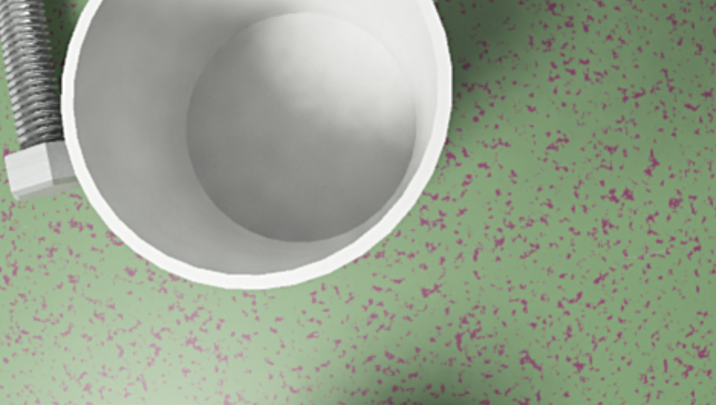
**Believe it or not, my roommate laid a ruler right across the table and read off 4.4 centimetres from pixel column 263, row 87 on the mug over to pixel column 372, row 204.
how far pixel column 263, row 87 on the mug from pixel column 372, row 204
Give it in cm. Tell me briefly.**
I get 4.4 centimeters.

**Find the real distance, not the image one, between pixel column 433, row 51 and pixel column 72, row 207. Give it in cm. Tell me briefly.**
I get 12.8 centimeters.

